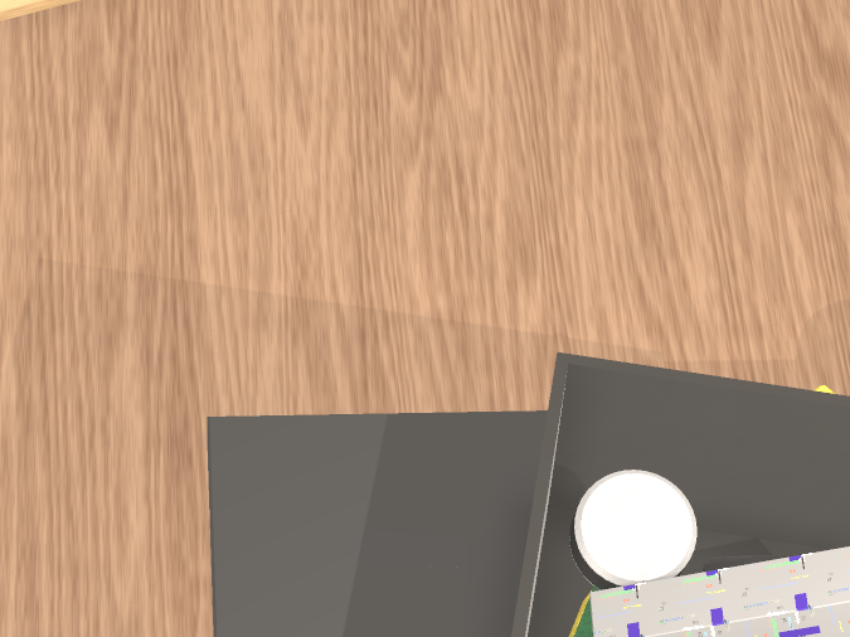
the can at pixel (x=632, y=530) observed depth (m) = 2.07
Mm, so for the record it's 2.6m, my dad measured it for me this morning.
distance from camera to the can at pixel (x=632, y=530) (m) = 2.6
